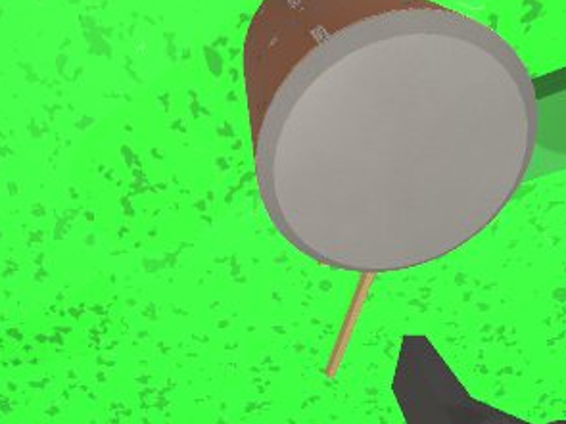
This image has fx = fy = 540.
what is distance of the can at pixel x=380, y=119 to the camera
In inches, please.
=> 5
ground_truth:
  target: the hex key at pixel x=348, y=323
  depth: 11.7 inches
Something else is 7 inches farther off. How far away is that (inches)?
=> 18.7
